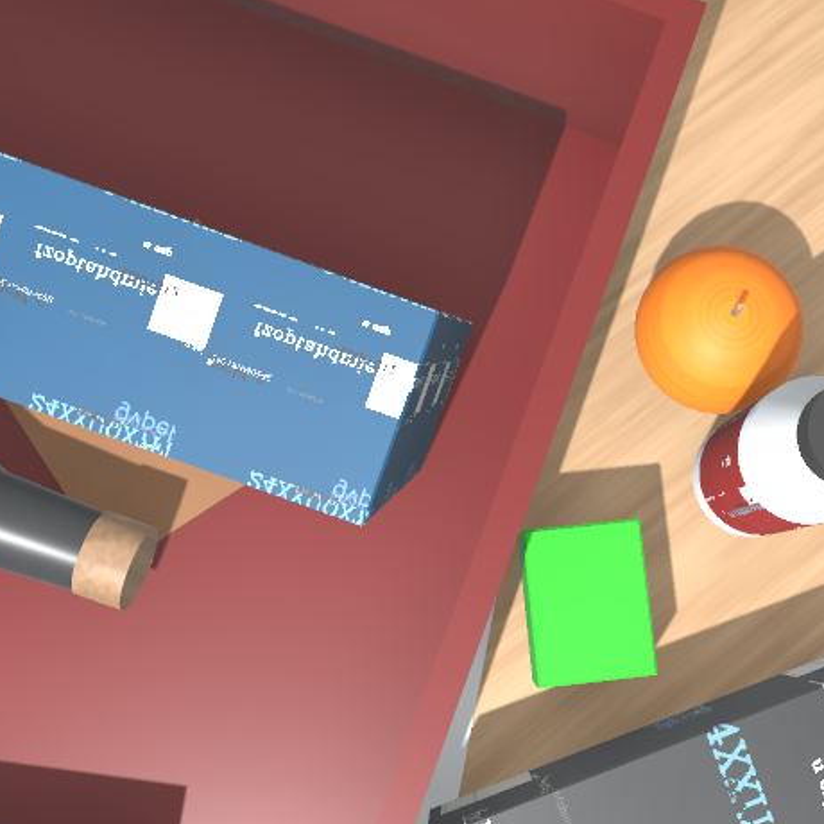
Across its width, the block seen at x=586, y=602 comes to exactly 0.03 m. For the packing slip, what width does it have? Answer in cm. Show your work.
Real span = 3.0 cm (given)
There's nothing to calculate: the width is 3.0 cm.
